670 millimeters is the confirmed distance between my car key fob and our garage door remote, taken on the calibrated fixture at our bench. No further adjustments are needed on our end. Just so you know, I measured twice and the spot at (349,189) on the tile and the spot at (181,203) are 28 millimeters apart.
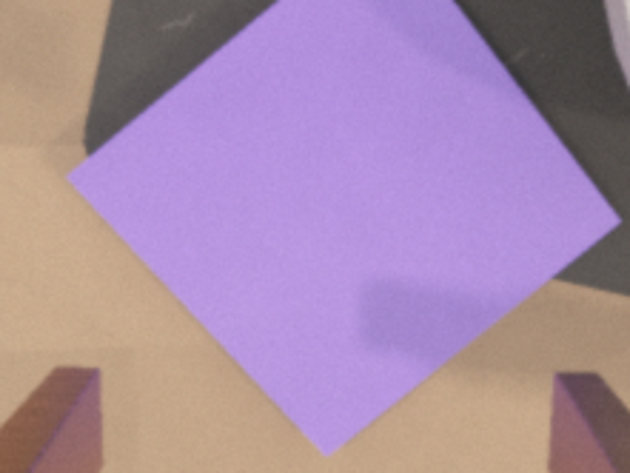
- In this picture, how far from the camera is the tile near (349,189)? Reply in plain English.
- The depth is 129 millimeters.
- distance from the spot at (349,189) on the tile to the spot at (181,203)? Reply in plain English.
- Based on your figure, 28 millimeters.
